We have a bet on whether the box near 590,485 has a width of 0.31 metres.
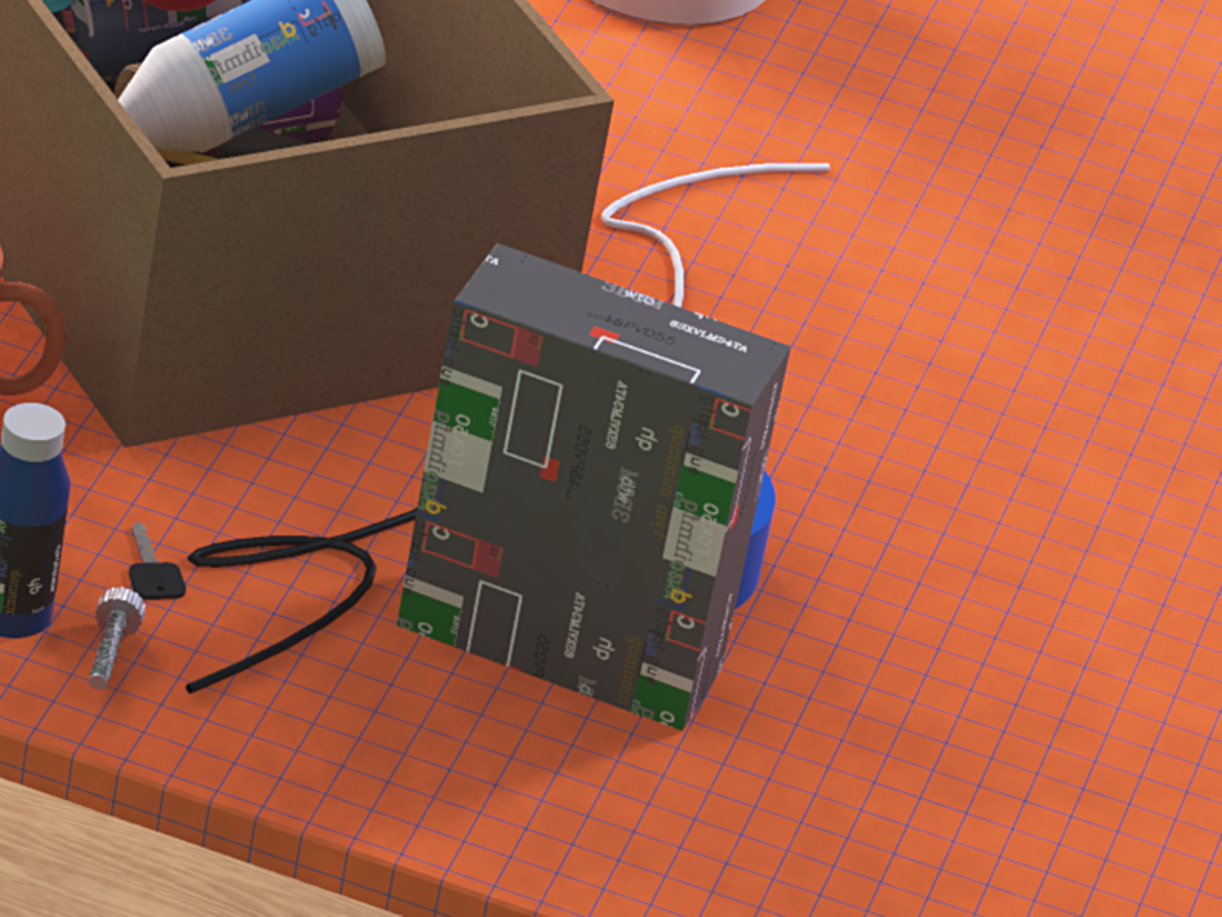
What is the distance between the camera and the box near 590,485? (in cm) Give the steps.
Actual size ≈ 16.3 cm
Endpoints: (427, 452), (752, 522)
Apparent size = sqrt((752 - 427)^2 + (522 - 452)^2) = 332 px
Focal length ≈ 6470 px
Depth = focal length * actual size / apparent size = 6470 * 16.3 / 332 = 317.7 cm
